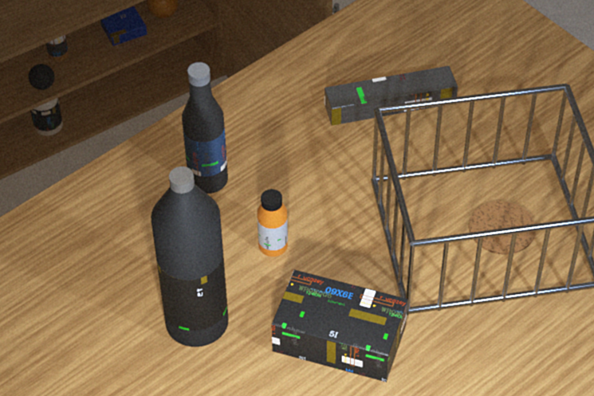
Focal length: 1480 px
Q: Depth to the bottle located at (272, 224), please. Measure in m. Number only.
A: 2.07
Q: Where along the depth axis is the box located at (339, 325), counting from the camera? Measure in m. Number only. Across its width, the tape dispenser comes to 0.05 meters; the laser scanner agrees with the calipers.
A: 1.97
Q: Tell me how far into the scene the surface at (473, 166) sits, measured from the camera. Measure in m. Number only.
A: 2.22
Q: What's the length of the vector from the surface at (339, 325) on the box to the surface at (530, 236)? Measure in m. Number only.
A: 0.35
